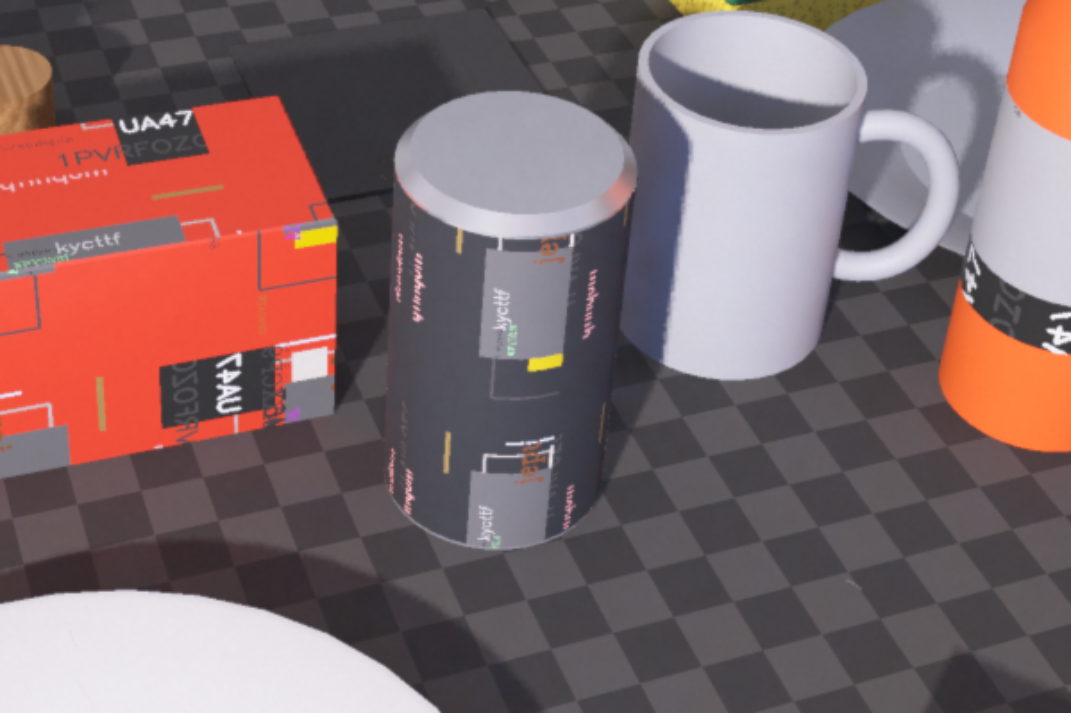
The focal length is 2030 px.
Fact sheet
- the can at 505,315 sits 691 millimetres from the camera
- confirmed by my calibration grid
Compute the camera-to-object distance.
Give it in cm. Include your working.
Distance from the camera = 69.1 cm, as given
There's nothing to calculate: the depth is 69.1 cm.
